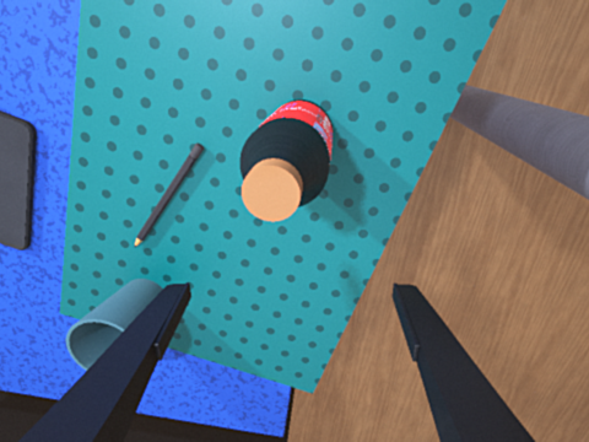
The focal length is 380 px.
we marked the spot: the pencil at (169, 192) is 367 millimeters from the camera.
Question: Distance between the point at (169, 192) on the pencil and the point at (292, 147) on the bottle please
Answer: 198 millimeters

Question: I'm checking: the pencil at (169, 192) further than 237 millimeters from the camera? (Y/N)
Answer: Y

